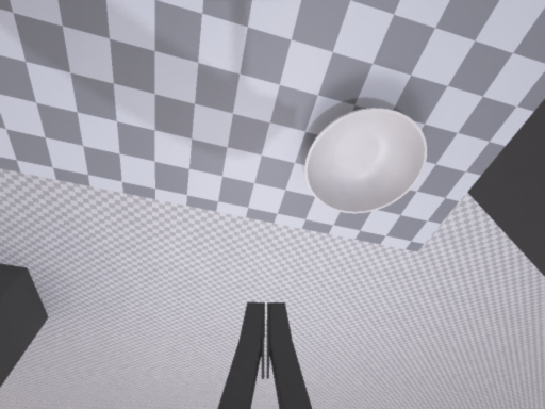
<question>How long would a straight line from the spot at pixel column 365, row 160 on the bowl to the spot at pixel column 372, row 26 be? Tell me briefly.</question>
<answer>Just about 16.7 cm.</answer>
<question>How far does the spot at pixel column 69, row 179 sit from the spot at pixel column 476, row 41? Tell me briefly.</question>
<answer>Estimated: 58 cm.</answer>
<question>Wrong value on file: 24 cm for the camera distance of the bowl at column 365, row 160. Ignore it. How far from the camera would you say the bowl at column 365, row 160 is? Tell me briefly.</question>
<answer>It's roughly 41.1 cm from the lens.</answer>
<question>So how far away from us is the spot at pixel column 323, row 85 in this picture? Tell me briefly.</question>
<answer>It's roughly 35.3 cm from the lens.</answer>
